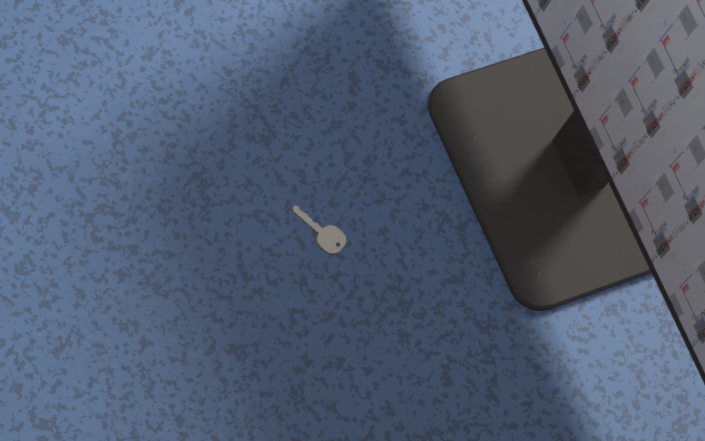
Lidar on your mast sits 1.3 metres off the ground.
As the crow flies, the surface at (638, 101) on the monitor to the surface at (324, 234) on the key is 0.3 metres.
